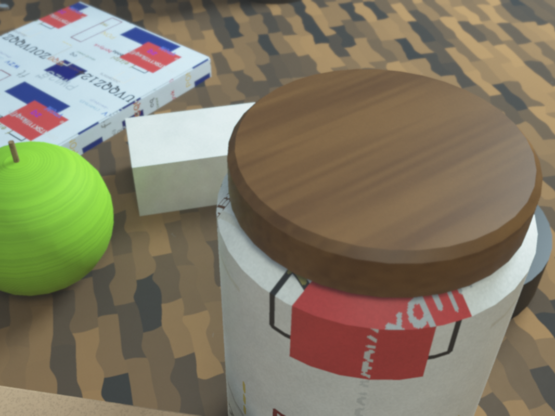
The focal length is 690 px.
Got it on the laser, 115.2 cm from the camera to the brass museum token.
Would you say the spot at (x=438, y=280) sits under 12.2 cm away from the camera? nope
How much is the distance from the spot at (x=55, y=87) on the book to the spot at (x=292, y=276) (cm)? 31.8
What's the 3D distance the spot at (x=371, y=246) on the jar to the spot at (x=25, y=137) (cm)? 29.7
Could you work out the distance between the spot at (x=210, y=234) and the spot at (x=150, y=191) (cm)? 3.8
